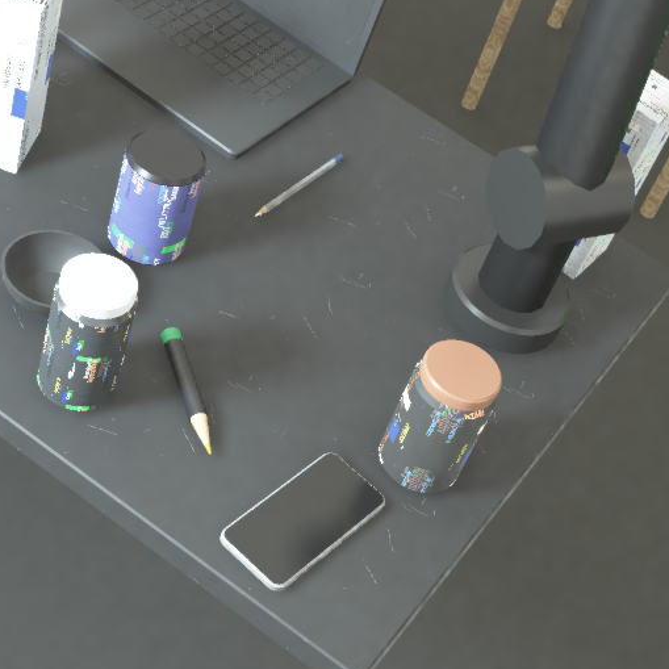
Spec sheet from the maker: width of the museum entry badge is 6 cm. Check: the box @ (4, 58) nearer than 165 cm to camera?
Yep.
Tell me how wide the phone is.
About 7 cm.
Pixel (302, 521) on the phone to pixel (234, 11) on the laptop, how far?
About 69 cm.
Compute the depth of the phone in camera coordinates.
About 129 cm.
